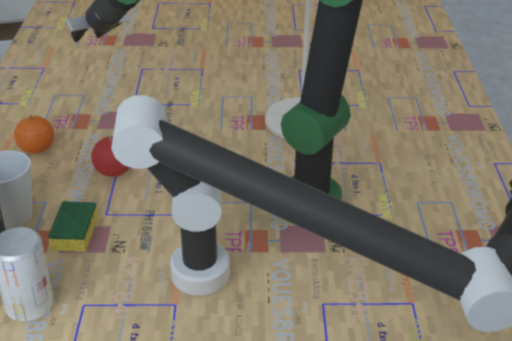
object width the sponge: 62 millimeters
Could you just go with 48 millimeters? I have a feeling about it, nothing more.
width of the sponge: 62 millimeters
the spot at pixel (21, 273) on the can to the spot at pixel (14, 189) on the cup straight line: 204 millimeters
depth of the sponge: 1158 millimeters
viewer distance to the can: 985 millimeters
